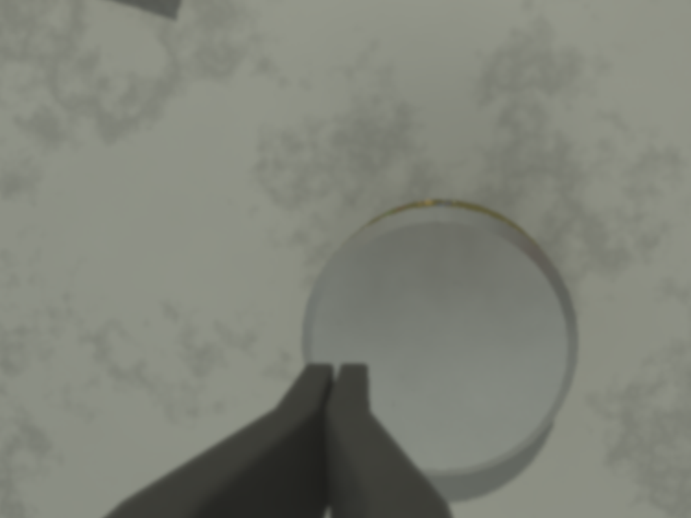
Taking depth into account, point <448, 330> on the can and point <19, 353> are 6.3 inches apart.
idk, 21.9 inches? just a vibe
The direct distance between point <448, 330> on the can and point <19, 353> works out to 6.3 inches.
